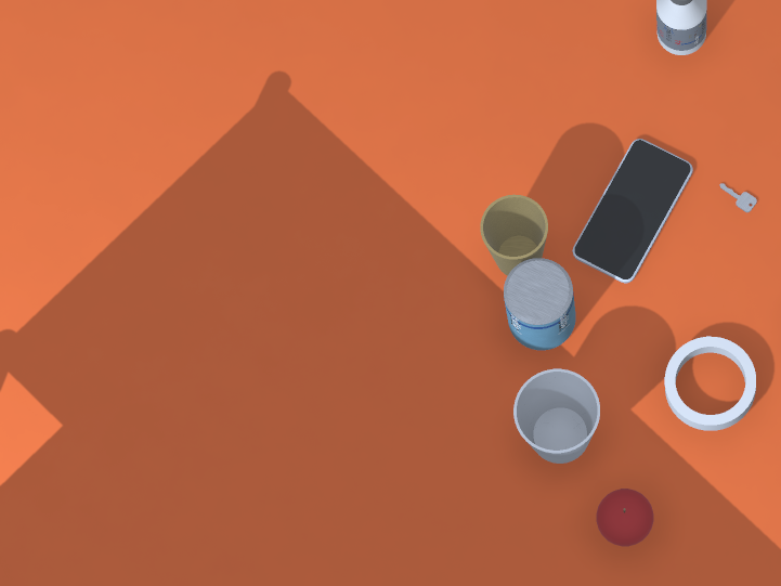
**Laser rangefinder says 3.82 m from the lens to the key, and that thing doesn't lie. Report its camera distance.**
3.82 m

